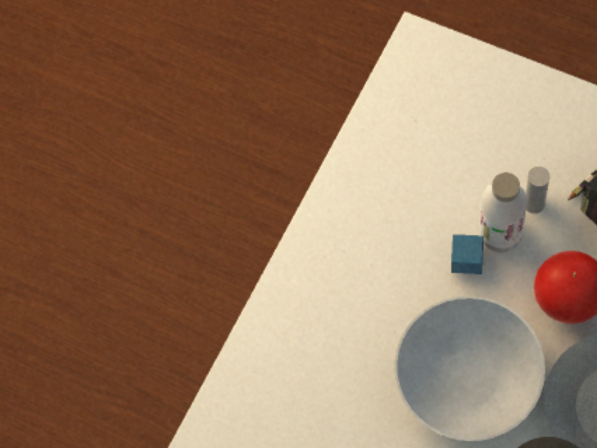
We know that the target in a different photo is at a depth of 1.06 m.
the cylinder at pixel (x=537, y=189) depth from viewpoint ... 1.45 m
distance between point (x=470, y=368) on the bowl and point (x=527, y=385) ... 0.07 m
